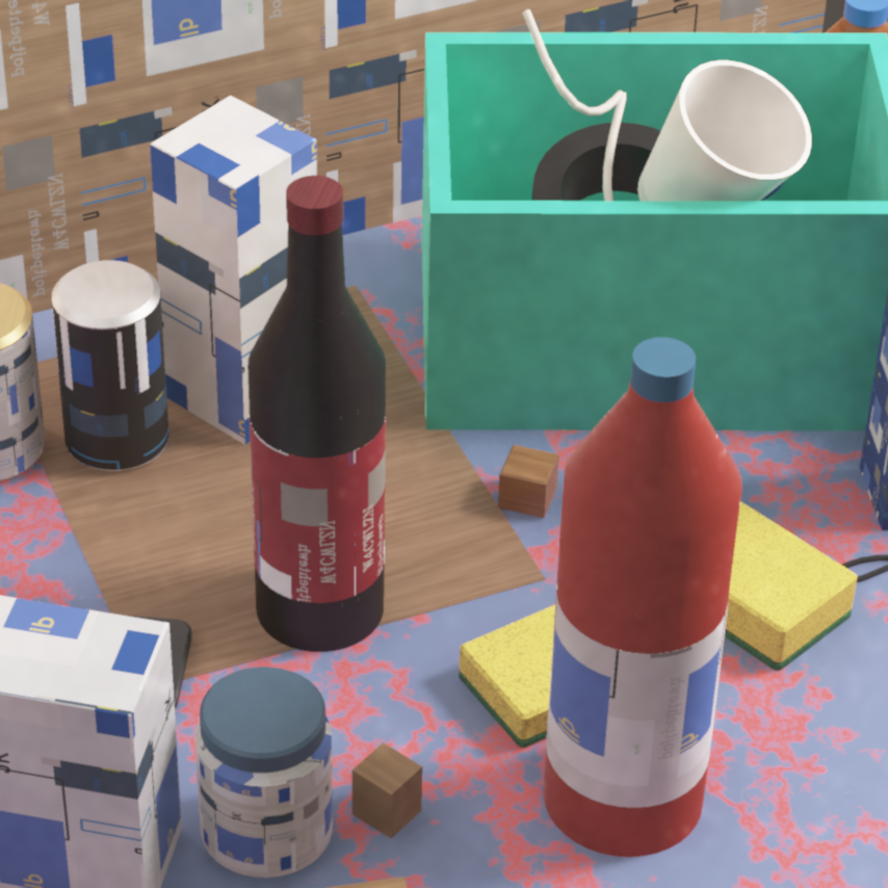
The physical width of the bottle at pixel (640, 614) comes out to 0.09 metres.
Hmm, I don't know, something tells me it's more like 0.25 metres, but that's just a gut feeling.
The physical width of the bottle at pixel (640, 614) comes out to 0.09 metres.
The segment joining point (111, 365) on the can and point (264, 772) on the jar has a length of 0.34 metres.
